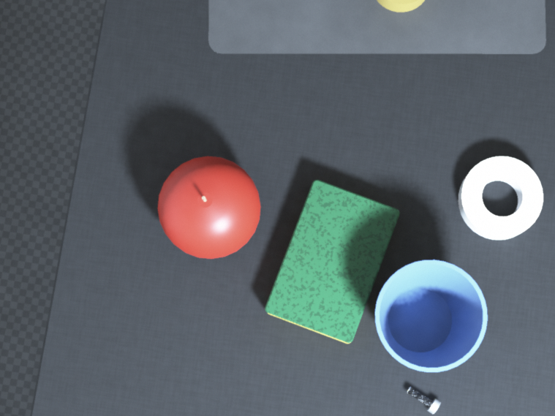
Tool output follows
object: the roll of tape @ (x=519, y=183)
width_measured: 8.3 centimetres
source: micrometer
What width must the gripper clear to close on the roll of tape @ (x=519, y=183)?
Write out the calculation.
Actual size = 8.3 cm (given)
So the width is 8.3 cm.
